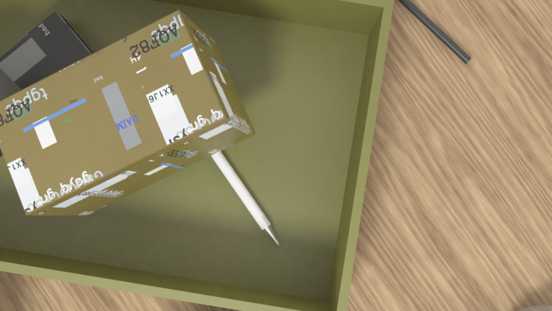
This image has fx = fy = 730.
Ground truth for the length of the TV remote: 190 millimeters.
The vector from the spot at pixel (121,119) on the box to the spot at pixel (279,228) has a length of 159 millimeters.
